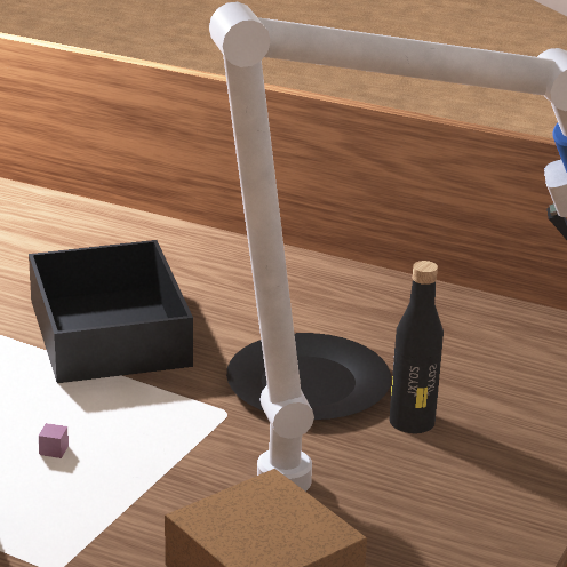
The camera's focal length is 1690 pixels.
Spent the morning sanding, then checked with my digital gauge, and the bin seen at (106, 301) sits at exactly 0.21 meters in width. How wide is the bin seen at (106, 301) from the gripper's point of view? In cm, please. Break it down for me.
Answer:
Real size: about 21.0 cm (from the question)
No estimate is needed, so the answer is 21.0 cm.
